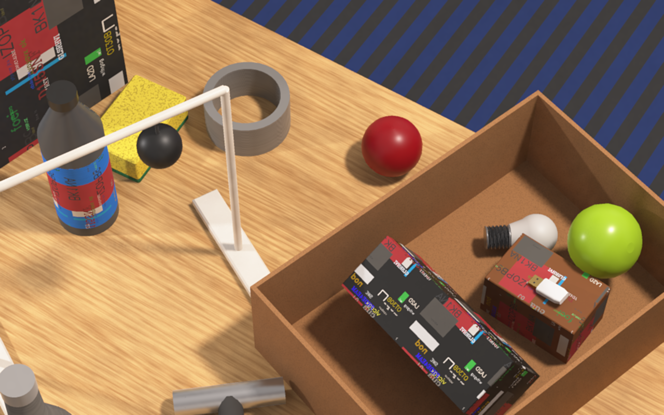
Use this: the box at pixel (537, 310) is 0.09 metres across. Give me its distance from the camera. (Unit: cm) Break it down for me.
Real size ≈ 9.0 cm (from the question)
Edge pixels: (495, 265), (593, 329)
Size in the image = sqrt((593 - 495)^2 + (329 - 265)^2) = 117 px
Focal length ≈ 1570 px
Depth = focal length * real size / size in the image = 1570 * 9.0 / 117 = 120.8 cm
